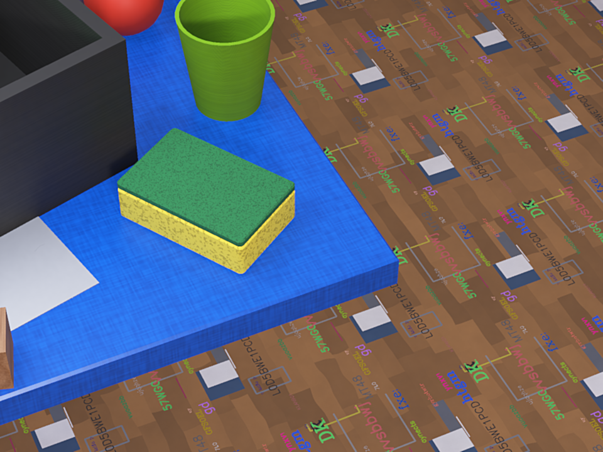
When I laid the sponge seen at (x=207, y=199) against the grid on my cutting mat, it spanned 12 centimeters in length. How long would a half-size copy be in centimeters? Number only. 6
